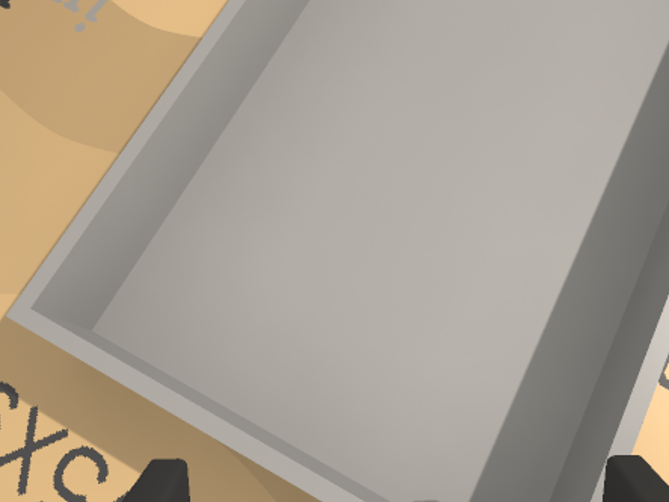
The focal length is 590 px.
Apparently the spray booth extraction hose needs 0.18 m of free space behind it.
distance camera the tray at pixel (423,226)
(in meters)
0.175 m

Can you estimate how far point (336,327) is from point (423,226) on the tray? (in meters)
0.04 m

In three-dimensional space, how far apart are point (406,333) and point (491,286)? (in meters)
0.028 m

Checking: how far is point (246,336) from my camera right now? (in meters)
0.17 m

